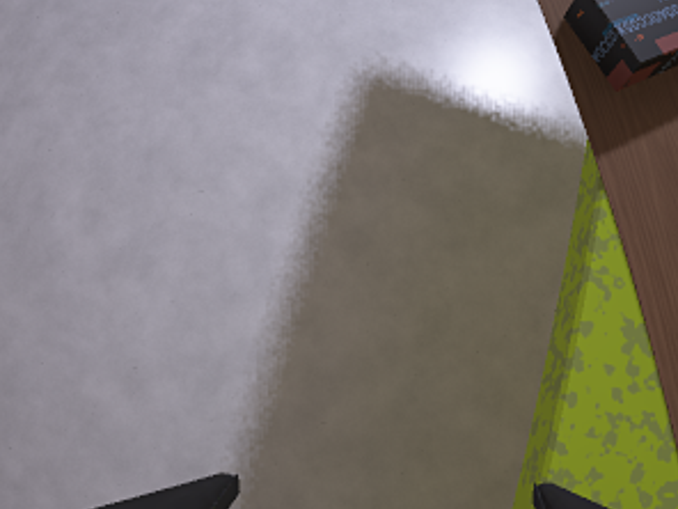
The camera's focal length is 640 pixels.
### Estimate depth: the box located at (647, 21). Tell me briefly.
I'd say 24.4 cm.

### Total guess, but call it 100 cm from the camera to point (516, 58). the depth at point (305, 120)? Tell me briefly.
I'd estimate 100.5 cm.

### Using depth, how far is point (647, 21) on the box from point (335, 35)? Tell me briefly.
About 86.2 cm.

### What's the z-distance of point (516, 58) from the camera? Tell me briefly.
The depth is 105.6 cm.

